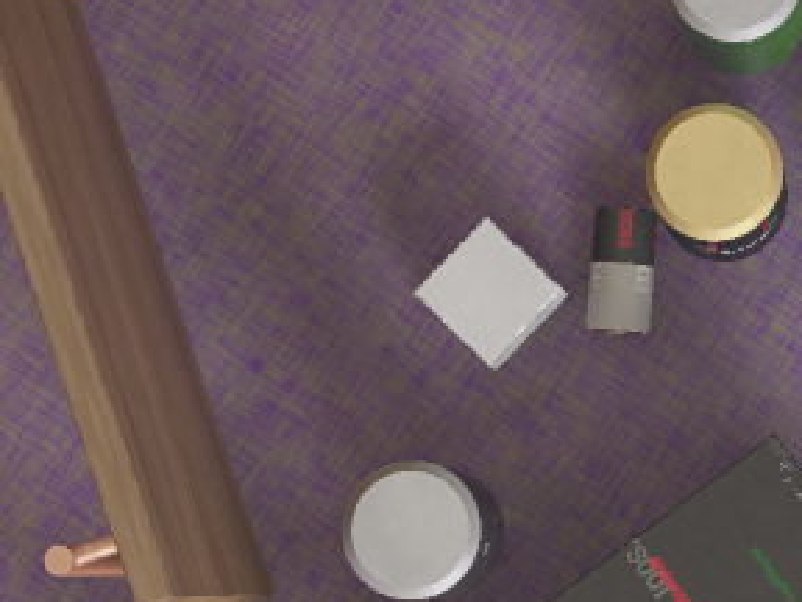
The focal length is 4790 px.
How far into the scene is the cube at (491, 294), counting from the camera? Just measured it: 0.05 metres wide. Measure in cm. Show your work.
True size ≈ 5.0 cm, as given
Edges: (451, 253), (531, 334)
Apparent size = √((531 - 451)² + (334 - 253)²) = 114 px
Distance = focal length · true size / apparent size = 4790 · 5.0 / 114 = 210.1 cm
